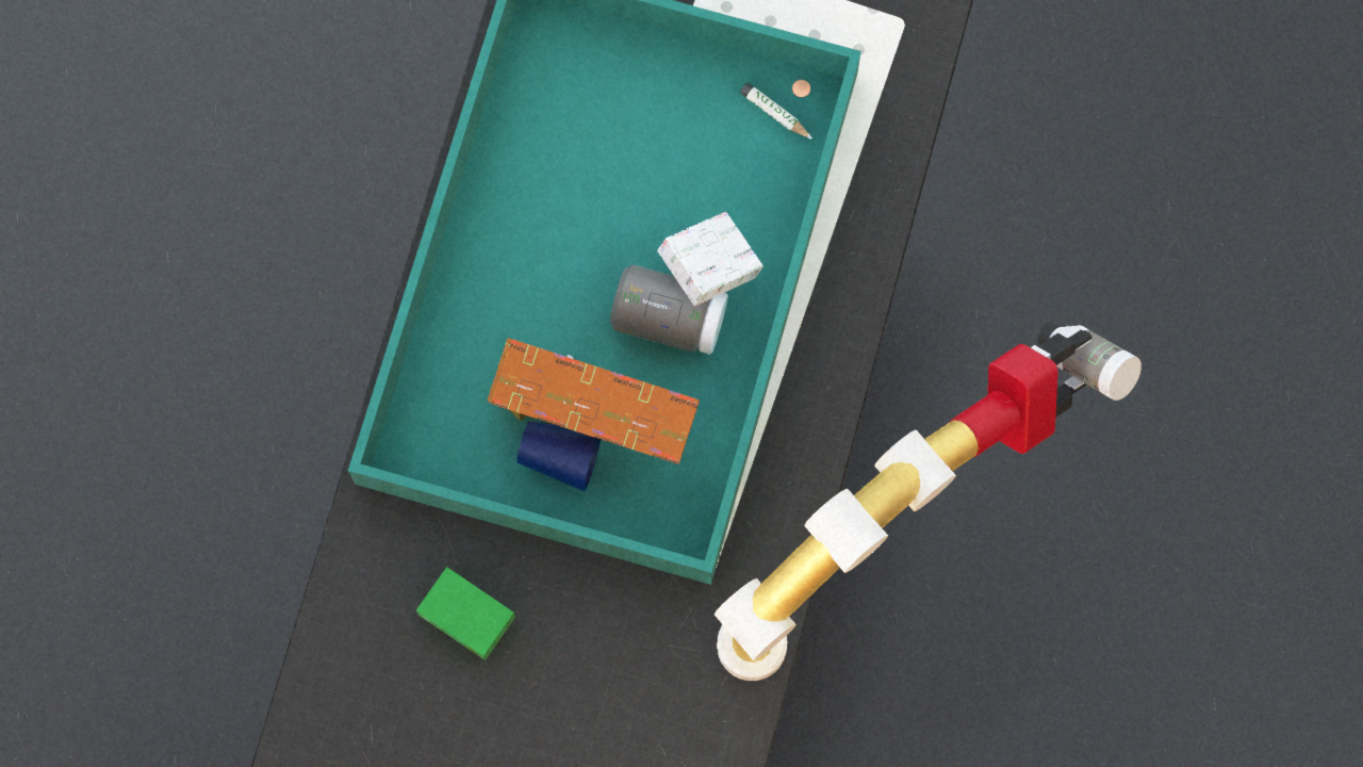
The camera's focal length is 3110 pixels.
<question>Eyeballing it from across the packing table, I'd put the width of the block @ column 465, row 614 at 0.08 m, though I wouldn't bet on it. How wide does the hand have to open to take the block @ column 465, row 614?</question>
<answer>0.06 m.</answer>
